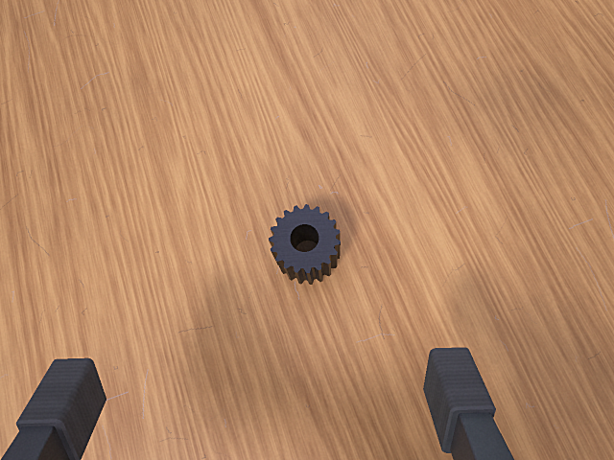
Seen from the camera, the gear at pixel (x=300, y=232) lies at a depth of 17 centimetres.
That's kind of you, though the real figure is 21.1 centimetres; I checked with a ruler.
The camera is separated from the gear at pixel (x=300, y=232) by 21.1 centimetres.
